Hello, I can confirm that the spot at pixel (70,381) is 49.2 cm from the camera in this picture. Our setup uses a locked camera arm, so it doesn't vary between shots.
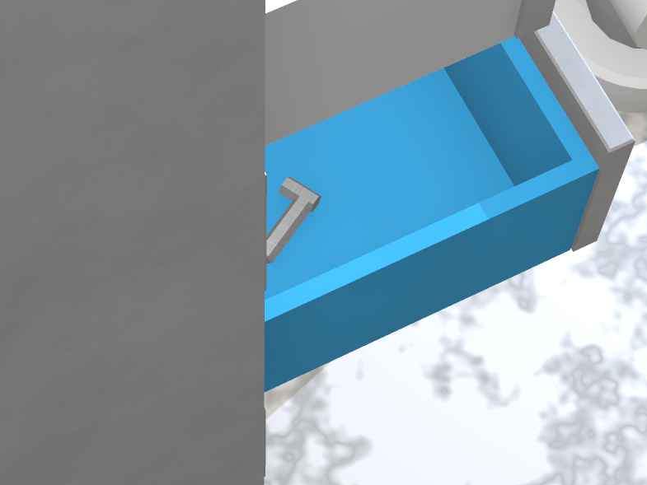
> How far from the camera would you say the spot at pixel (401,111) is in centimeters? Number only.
67.4
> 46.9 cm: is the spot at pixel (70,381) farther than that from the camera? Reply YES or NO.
YES.
